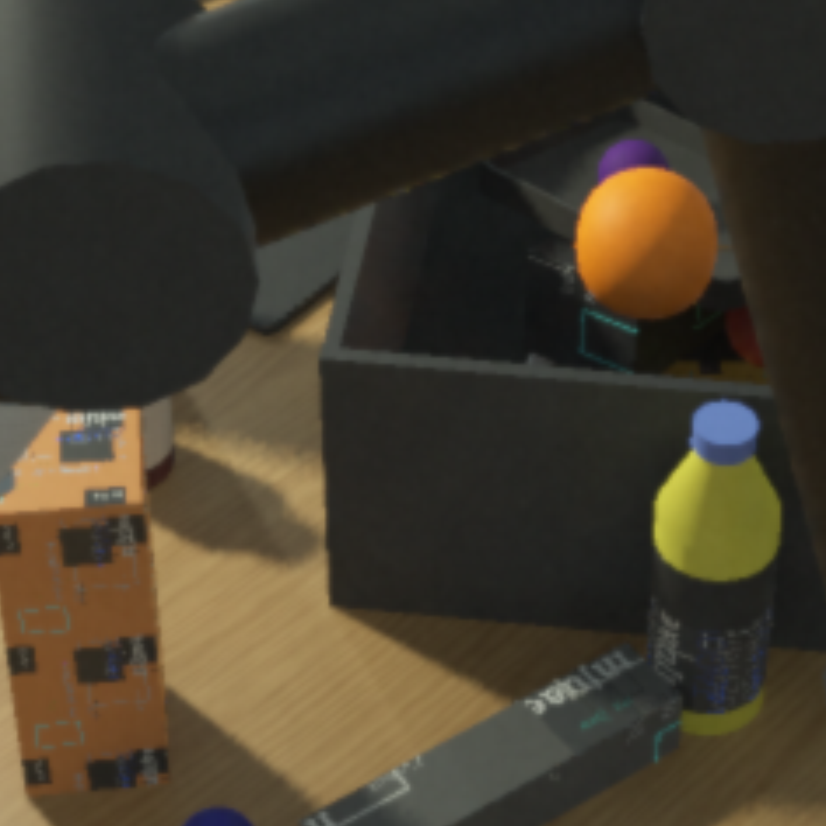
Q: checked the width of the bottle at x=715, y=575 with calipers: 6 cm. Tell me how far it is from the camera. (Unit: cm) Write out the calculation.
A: True size ≈ 6.0 cm (as stated)
Edge pixels: (652, 564), (775, 572)
Apparent size = √((775 - 652)² + (572 - 564)²) = 123 px
Focal length ≈ 2900 px
Distance from the camera = focal length · true size / apparent size = 2900 · 6.0 / 123 = 141.5 cm
